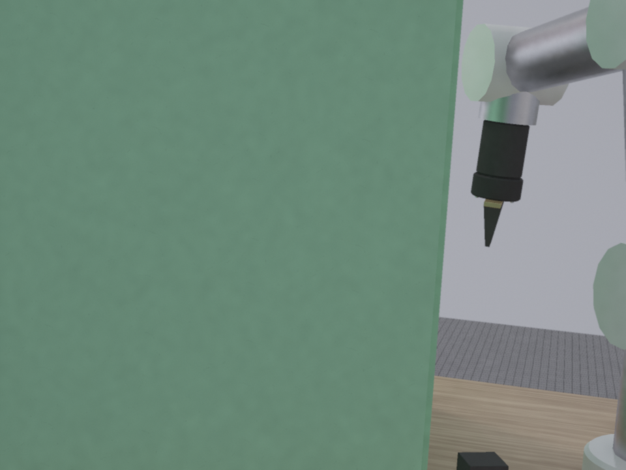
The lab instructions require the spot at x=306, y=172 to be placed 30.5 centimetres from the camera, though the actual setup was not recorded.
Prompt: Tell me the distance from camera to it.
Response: The camera is 75.8 centimetres from the spot at x=306, y=172.

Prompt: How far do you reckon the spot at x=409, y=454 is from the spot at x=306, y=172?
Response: Estimated: 25.1 centimetres.

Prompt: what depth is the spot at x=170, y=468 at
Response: Estimated at 80.3 centimetres.

